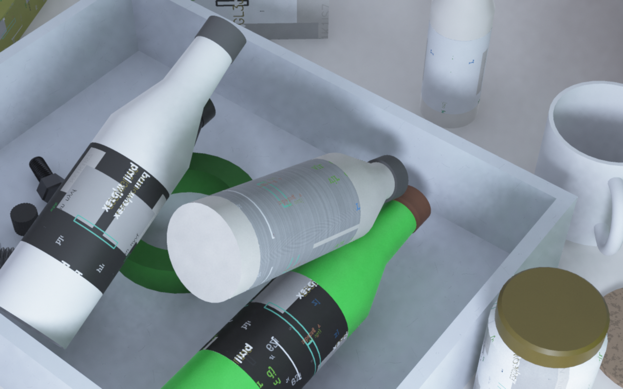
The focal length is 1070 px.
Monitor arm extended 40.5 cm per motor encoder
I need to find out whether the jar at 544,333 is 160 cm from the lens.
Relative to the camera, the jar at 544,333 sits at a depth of 56 cm.
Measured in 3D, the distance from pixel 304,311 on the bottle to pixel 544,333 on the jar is 14.8 cm.
